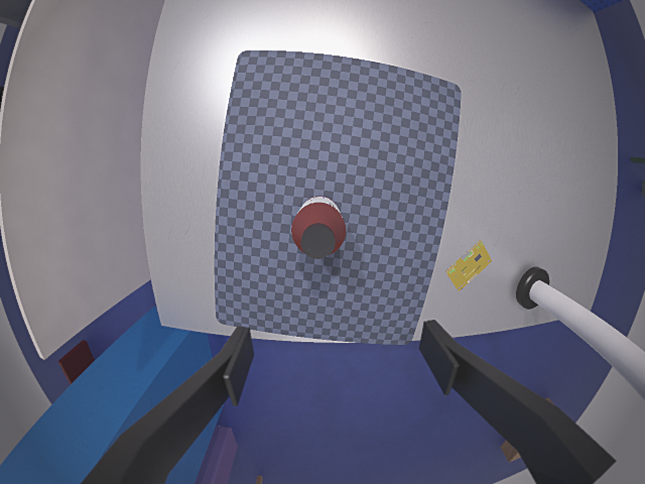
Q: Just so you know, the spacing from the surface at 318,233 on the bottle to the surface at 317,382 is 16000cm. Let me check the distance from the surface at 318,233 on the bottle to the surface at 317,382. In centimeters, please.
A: It looks closer to 159cm, so I'd double-check that 16000cm.
